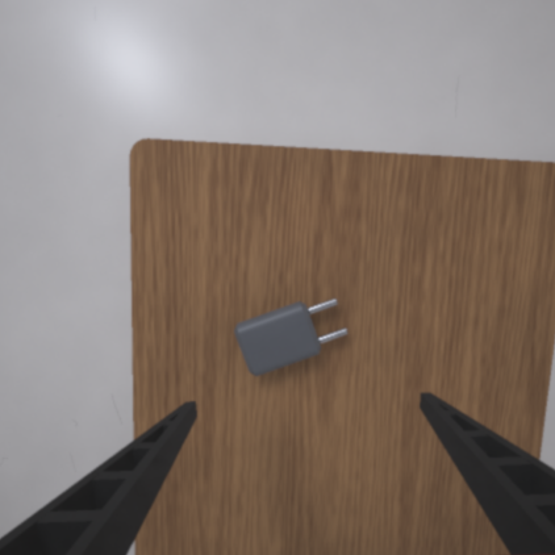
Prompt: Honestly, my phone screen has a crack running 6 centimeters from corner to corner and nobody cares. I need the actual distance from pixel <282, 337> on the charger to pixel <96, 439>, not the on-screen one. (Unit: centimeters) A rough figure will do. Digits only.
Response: 14

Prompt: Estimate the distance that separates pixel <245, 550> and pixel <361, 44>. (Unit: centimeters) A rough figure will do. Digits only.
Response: 32

